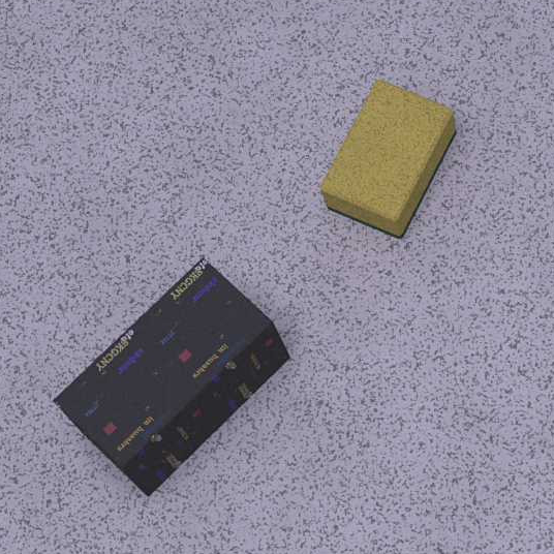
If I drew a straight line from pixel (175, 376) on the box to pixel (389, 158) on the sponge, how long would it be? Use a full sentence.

The straight-line distance between pixel (175, 376) on the box and pixel (389, 158) on the sponge is 0.21 m.

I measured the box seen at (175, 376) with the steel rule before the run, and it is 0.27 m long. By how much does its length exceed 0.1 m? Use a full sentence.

That would be 0.17 m.

